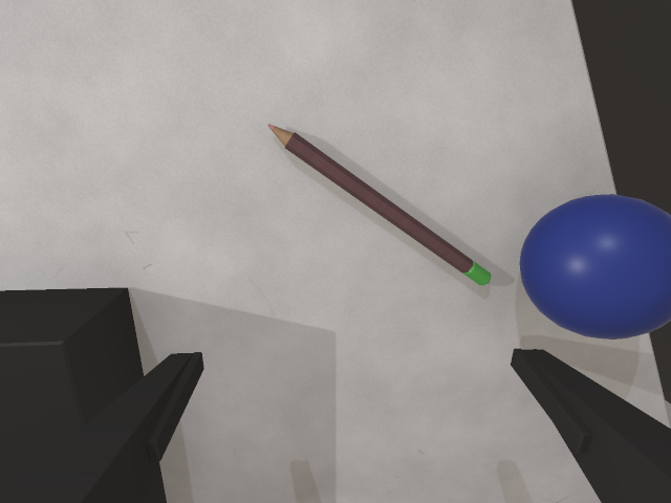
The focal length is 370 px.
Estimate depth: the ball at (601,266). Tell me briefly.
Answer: It's about 0.125 m away.
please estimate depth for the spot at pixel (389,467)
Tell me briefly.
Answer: Approximately 0.21 m.
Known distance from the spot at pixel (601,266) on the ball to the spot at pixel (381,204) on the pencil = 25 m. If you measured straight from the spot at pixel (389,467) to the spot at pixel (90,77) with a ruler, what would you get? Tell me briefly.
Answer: It comes to 0.235 m.
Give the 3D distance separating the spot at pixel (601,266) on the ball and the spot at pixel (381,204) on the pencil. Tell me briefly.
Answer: It looks closer to 0.081 m, so I'd double-check that 25 m.
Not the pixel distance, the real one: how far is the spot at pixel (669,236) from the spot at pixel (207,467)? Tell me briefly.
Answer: Just about 0.23 m.
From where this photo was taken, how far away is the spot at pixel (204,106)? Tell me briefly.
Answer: Its depth is about 0.147 m.
